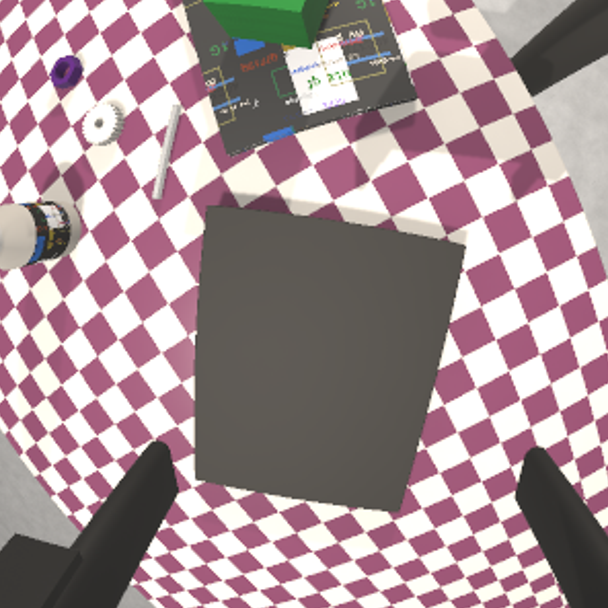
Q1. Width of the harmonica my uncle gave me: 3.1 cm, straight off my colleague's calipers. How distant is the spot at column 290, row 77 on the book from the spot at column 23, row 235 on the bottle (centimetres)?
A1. ~21.6 cm

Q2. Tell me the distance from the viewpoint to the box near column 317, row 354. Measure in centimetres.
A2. ~29.3 cm

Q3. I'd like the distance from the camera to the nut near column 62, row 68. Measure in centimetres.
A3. ~28.9 cm

